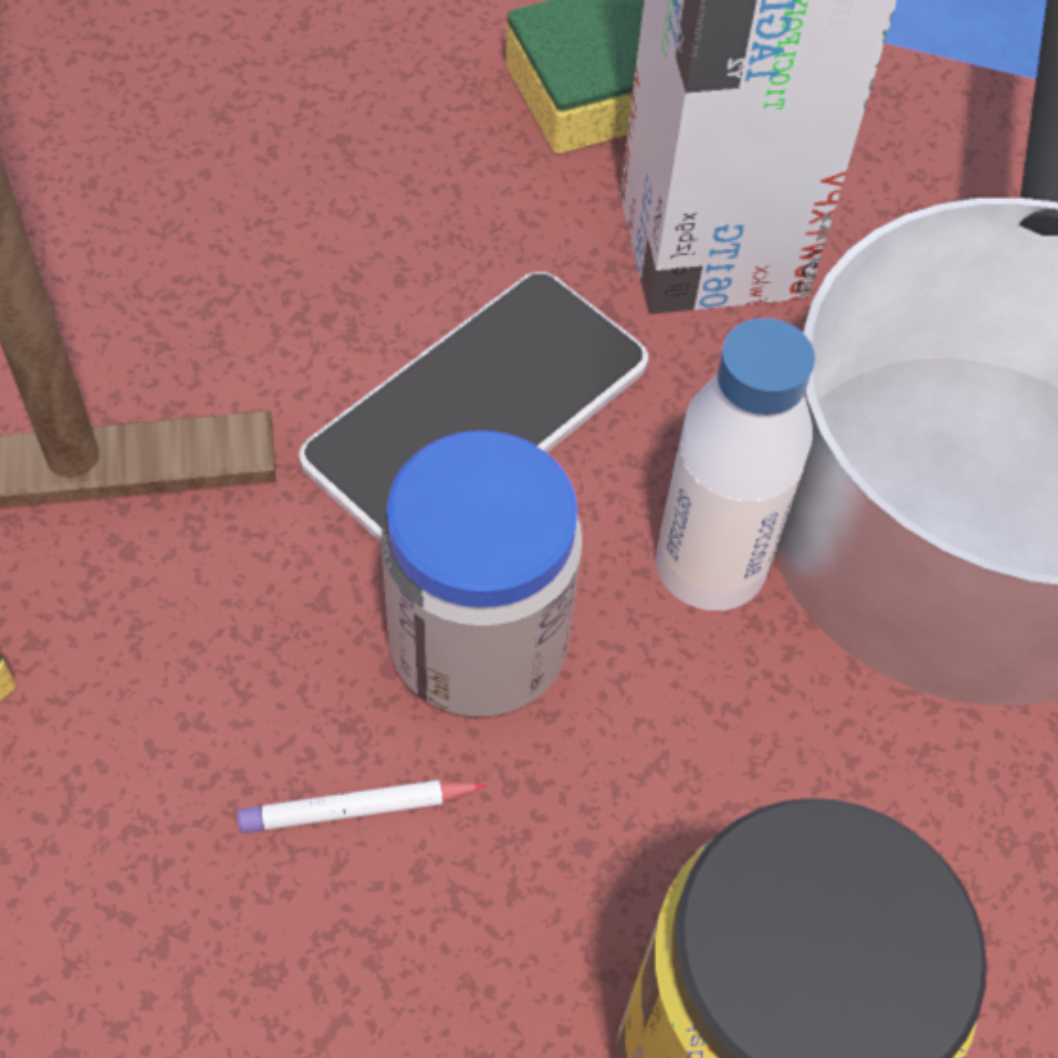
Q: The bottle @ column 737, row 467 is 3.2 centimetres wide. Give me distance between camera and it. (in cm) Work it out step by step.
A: Physical size ≈ 3.2 cm (from the question)
Endpoints: (678, 444), (796, 483)
Size in the image = √((796 - 678)² + (483 - 444)²) = 124 px
Focal length ≈ 1590 px
Distance = focal length · physical size / size in the image = 1590 · 3.2 / 124 = 41.0 cm
